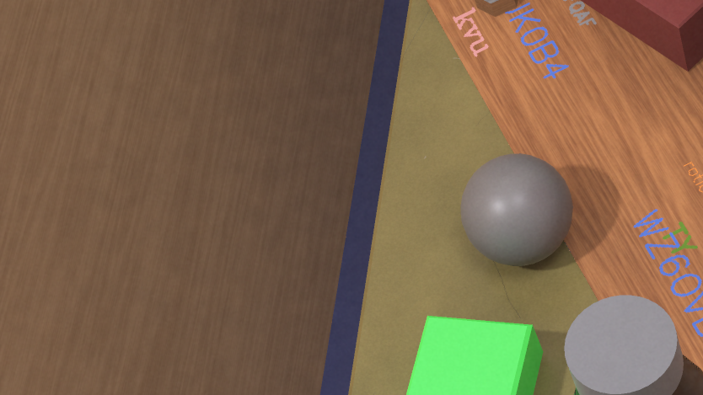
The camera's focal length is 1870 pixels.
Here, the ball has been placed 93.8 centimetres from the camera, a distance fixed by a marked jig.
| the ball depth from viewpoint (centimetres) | 93.8 |
